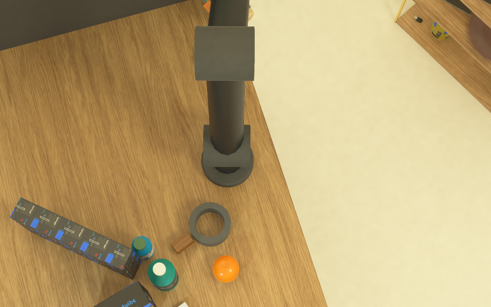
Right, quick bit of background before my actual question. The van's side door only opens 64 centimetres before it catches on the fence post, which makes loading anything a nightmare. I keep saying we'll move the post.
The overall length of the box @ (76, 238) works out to 34 centimetres.
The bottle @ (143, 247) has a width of 5 centimetres.
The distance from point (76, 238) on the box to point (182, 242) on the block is 29 centimetres.
